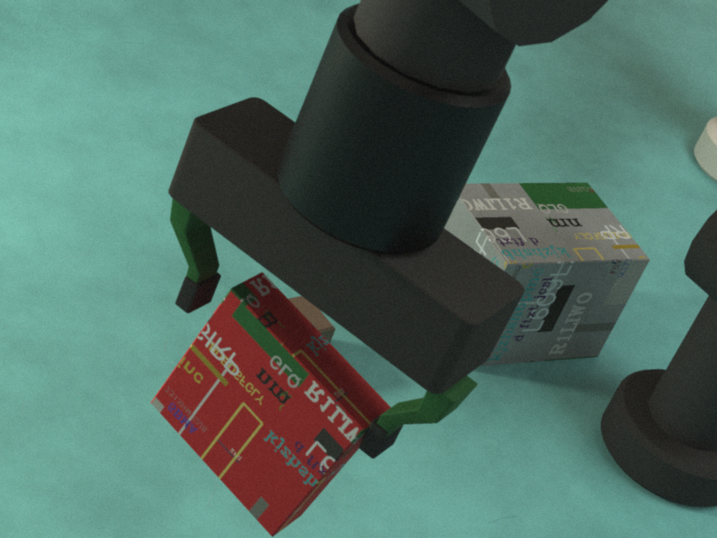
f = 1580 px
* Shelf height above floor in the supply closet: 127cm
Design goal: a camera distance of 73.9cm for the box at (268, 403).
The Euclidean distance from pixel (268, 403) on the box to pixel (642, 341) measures 56.9cm.
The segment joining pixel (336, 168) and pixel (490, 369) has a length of 53.2cm.
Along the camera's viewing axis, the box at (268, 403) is 71.6cm out.
